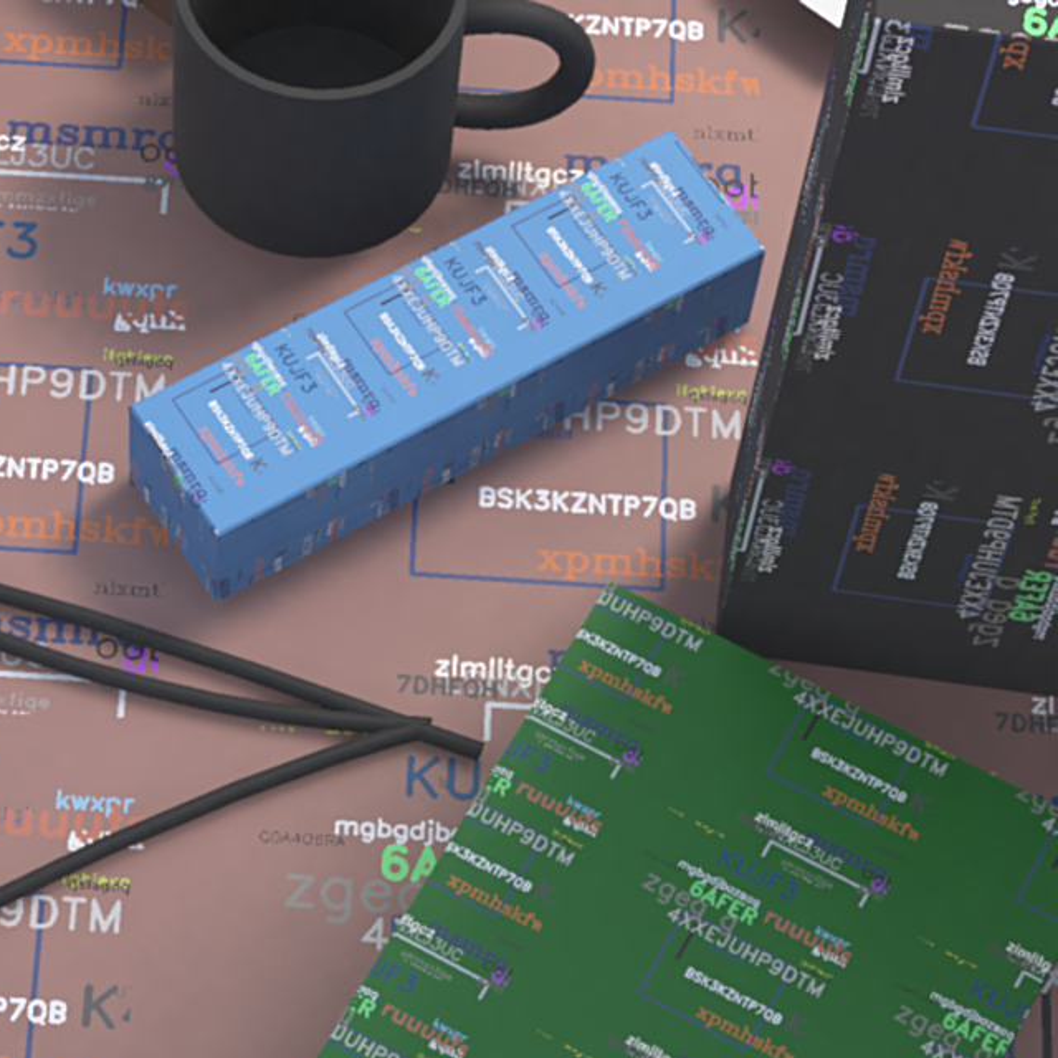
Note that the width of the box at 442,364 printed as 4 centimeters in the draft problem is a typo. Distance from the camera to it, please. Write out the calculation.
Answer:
True size ≈ 5.7 cm
Endpoints: (398, 270), (495, 454)
Apparent size = √((495 − 398)² + (454 − 270)²) = 208 px
Focal length ≈ 4220 px
Depth = focal length × true size / apparent size = 4220 × 5.7 / 208 = 115.6 cm
